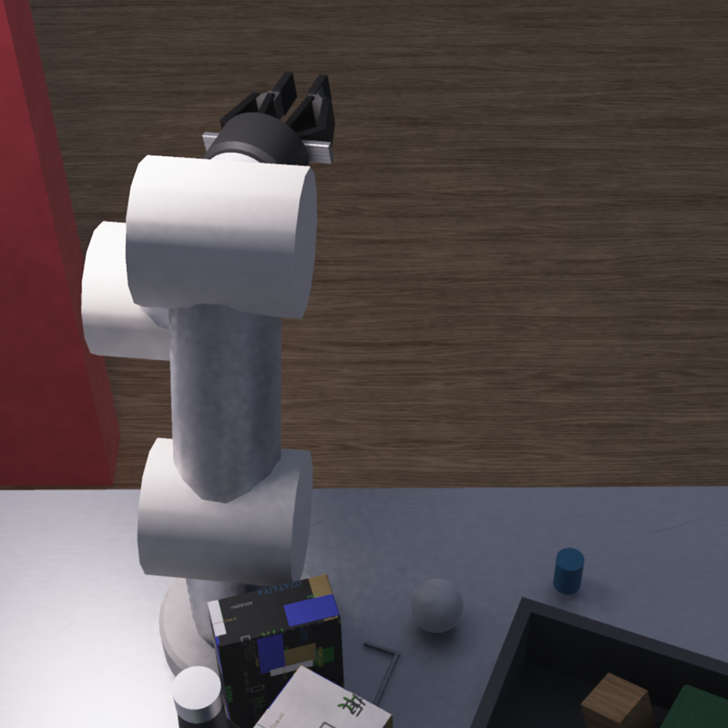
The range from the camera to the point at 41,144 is 75.6 inches.
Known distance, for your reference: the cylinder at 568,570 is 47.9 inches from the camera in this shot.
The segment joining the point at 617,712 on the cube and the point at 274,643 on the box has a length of 10.1 inches.
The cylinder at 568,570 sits 47.9 inches from the camera.
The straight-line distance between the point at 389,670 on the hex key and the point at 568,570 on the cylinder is 6.5 inches.
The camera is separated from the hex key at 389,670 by 46.9 inches.
